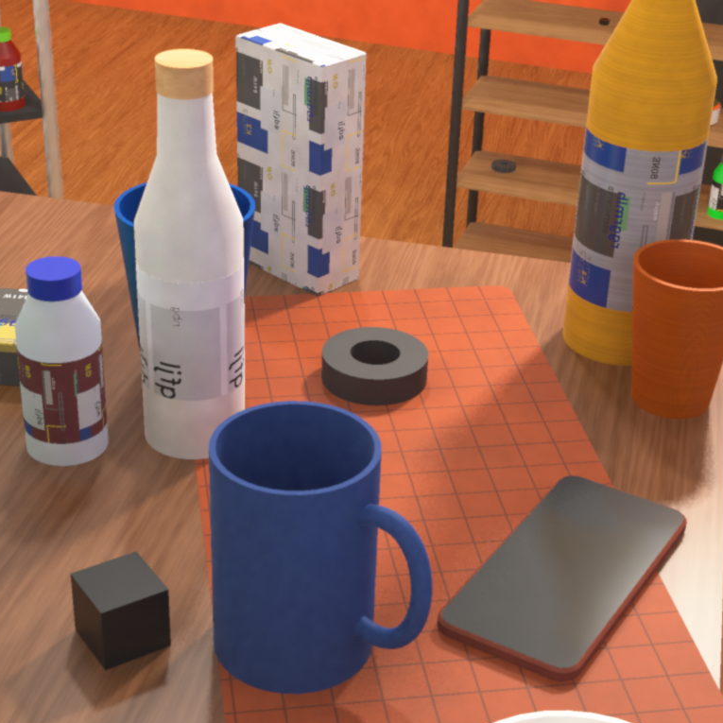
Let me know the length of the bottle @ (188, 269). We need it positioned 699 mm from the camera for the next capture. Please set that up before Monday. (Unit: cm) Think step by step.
Depth ≈ 84.2 cm
Edge pixels: (183, 49), (195, 458)
Apparent span = √((195 - 183)² + (458 - 49)²) = 409 px
Focal length ≈ 1520 px
Physical span = depth · apparent span / focal length = 84.2 · 409 / 1520 = 22.7 cm
